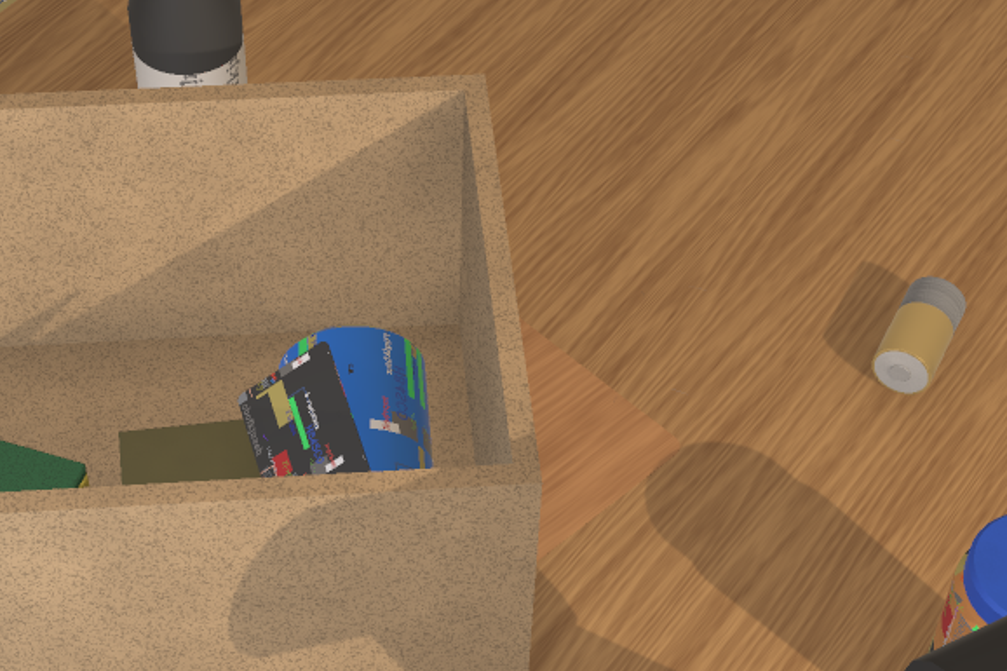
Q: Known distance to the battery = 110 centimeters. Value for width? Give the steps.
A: Depth = 110.0 cm (from the question)
Edges: (892, 321), (944, 348)
Apparent size = sqrt((944 - 892)^2 + (348 - 321)^2) = 59 px
Focal length ≈ 2080 px
Real size = depth * apparent size / focal length = 110.0 * 59 / 2080 = 3.1 cm
